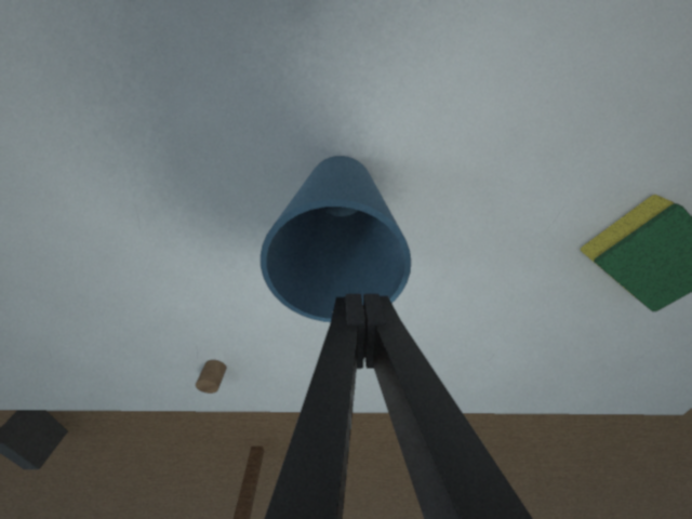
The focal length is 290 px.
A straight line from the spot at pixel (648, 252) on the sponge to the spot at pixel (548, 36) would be 182 millimetres long.
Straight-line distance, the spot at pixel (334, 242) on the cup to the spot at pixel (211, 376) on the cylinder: 236 millimetres.
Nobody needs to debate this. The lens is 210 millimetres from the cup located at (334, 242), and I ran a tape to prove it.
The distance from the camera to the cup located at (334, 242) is 210 millimetres.
